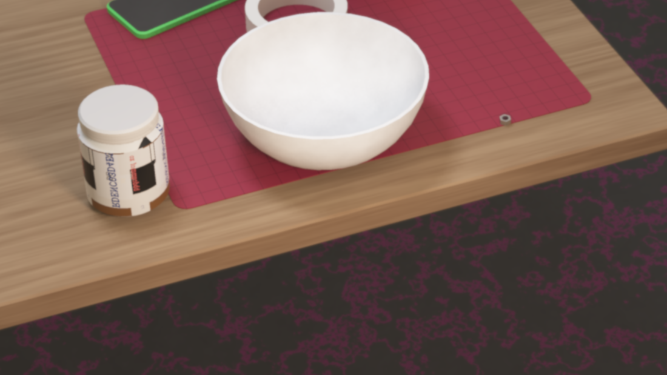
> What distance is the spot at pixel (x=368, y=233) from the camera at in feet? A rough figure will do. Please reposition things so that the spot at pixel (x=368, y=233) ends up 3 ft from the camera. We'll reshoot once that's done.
around 8 ft
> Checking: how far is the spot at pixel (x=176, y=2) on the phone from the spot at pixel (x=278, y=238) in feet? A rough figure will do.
around 1 ft
